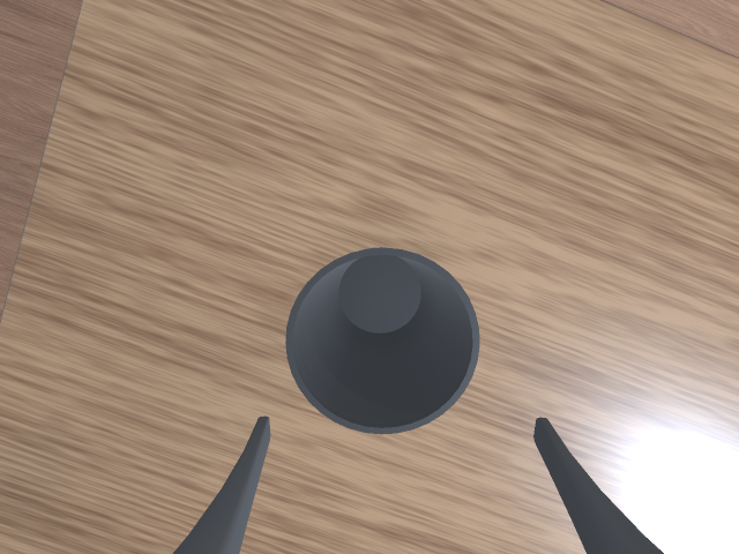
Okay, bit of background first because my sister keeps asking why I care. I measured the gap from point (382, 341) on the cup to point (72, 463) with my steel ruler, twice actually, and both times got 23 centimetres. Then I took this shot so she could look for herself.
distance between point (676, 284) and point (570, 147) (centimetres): 11
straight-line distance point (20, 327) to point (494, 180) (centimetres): 31.5
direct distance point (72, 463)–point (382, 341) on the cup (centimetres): 23
